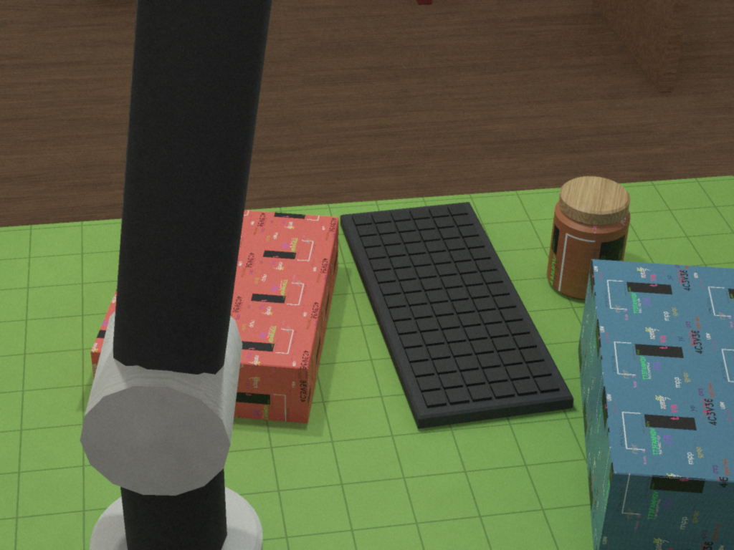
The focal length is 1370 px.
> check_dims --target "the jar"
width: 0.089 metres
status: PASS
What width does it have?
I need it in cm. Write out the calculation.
True span = 8.9 cm, as given
There's nothing to calculate: the width is 8.9 cm.
